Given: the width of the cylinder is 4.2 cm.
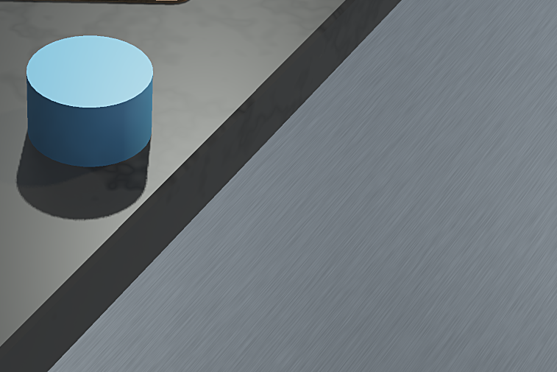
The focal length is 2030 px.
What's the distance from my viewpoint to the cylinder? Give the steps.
True size = 4.2 cm (from the question)
Opposite edges: (27, 100), (151, 100)
Size in pixels = 151 - 27 = 124 px
Depth = focal length * true size / size in pixels = 2030 * 4.2 / 124 = 68.8 cm
